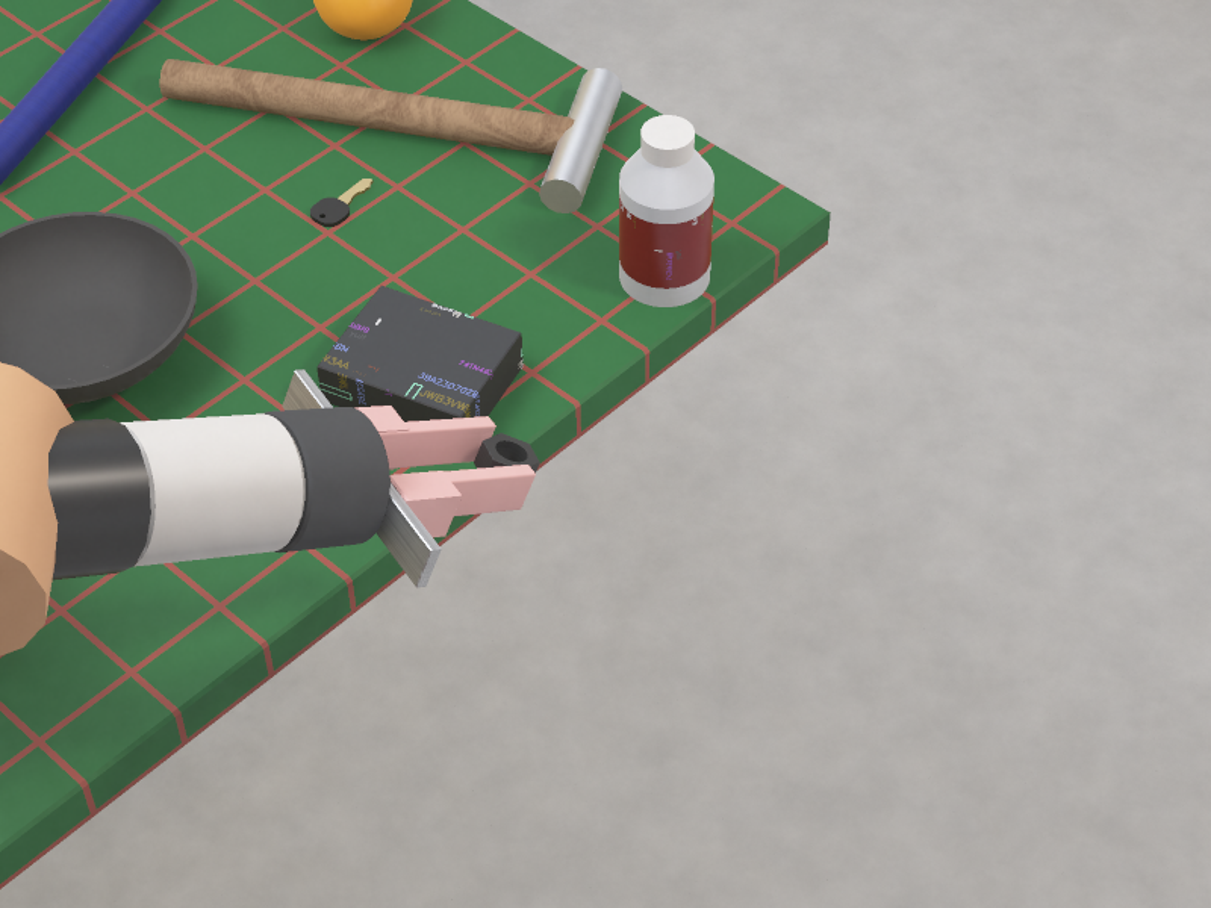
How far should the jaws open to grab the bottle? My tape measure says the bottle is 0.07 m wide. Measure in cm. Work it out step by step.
Actual size ≈ 7.0 cm, as given
So the width is 7.0 cm.
